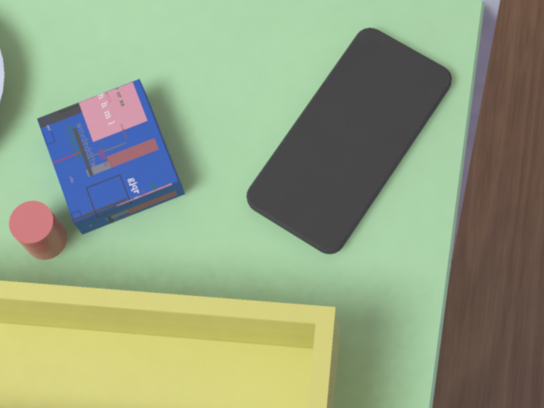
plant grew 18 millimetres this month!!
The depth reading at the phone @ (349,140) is 835 millimetres.
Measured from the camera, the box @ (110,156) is 826 millimetres away.
